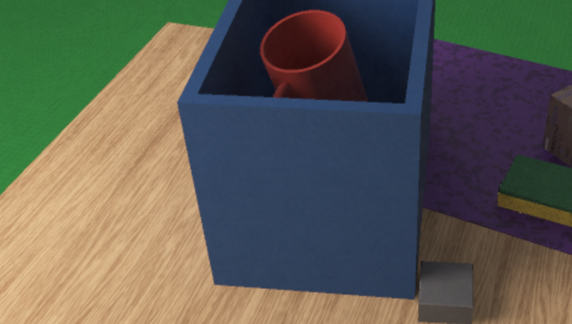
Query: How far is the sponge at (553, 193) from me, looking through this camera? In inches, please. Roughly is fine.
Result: 33
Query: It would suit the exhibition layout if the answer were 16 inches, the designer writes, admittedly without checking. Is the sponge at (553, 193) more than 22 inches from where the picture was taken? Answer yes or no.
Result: yes
